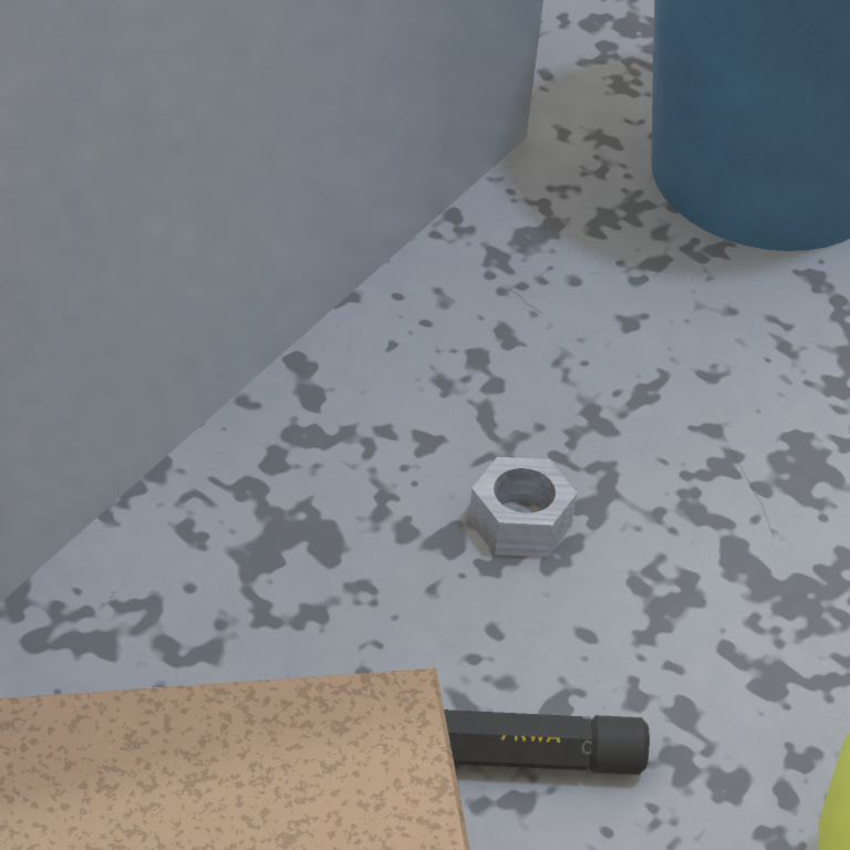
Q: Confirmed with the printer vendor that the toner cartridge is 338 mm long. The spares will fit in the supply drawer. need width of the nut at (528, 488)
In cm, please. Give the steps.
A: Depth ≈ 42.5 cm
Endpoints: (470, 504), (574, 509)
Apparent span = sqrt((574 - 470)^2 + (509 - 504)^2) = 104 px
Focal length ≈ 2430 px
Actual span = depth * apparent span / focal length = 42.5 * 104 / 2430 = 1.8 cm
